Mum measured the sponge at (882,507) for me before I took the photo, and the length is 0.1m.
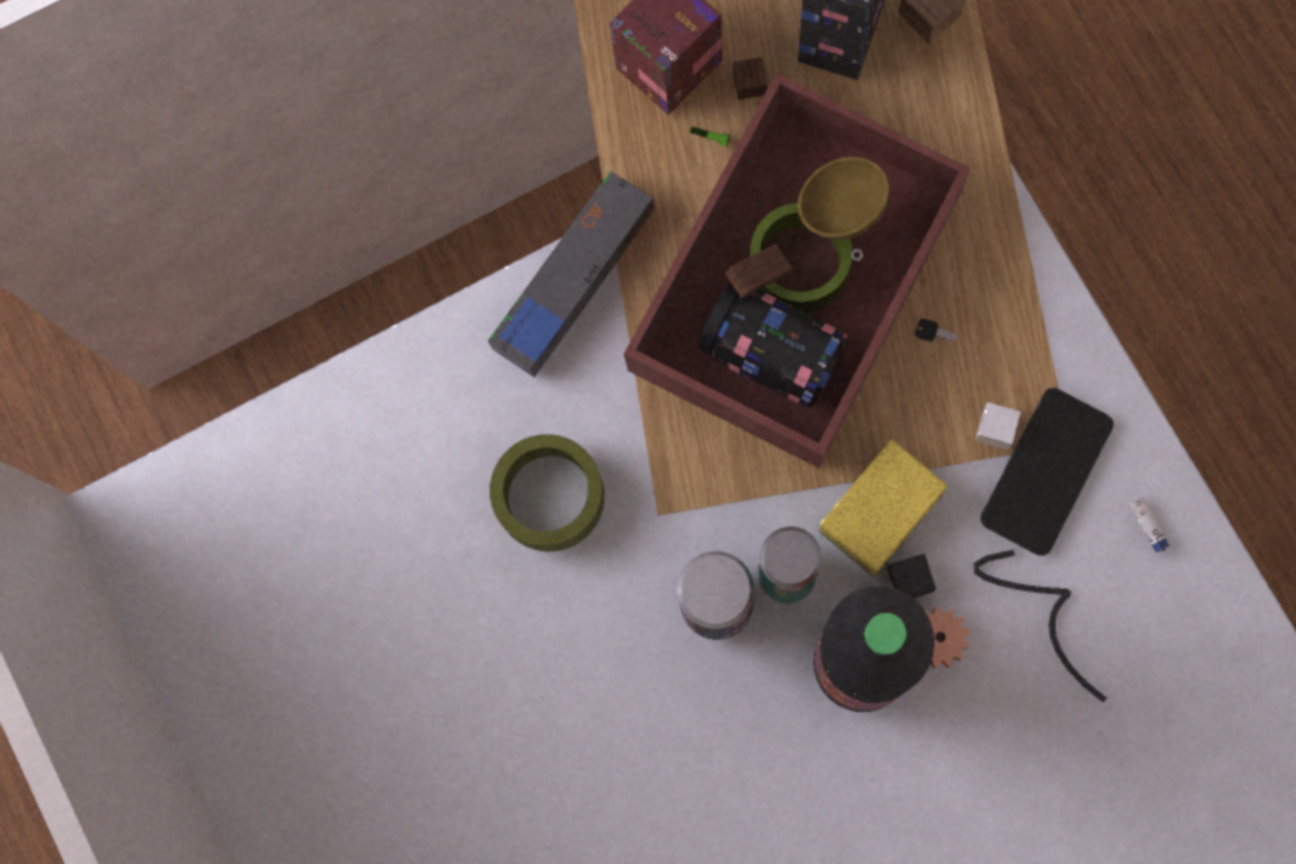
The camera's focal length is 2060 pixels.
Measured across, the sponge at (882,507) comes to 0.06m.
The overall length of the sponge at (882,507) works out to 0.1m.
